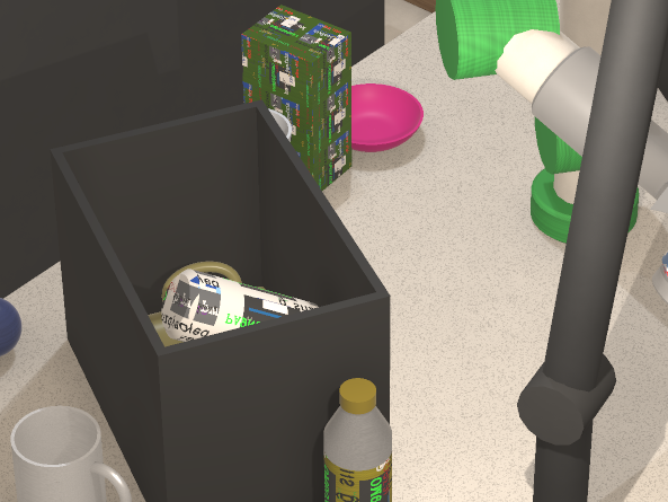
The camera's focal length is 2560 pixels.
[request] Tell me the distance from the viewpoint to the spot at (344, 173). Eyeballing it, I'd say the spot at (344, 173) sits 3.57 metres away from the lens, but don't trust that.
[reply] about 2.59 metres
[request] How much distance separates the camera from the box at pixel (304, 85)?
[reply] about 2.47 metres
